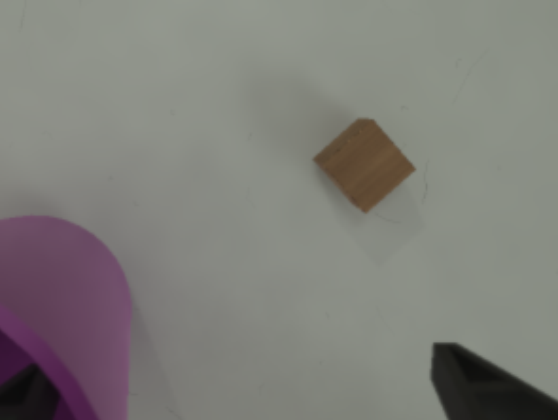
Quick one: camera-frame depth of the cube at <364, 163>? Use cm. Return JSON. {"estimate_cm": 18.1}
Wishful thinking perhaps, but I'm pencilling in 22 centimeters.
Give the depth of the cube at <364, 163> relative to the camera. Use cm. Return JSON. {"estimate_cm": 18.1}
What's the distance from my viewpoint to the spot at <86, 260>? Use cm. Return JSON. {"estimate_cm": 15.7}
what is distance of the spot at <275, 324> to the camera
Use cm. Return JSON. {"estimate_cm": 20.5}
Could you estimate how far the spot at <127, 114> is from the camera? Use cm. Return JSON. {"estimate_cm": 19}
